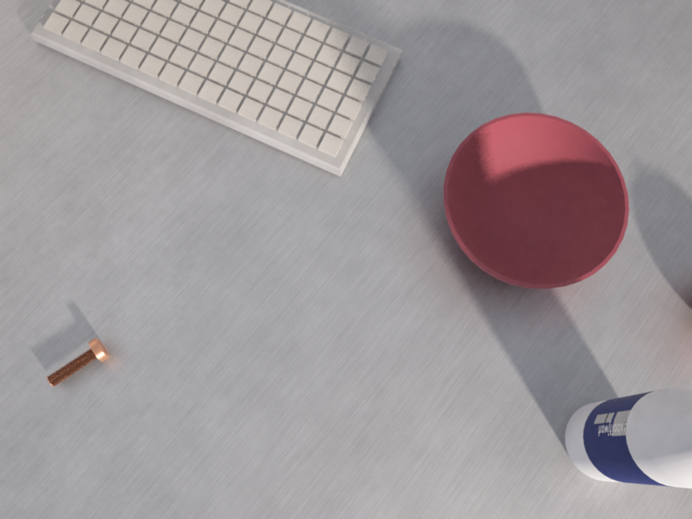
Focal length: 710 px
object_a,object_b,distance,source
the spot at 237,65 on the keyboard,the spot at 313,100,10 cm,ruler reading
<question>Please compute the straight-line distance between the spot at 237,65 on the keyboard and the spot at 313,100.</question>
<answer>10 cm</answer>
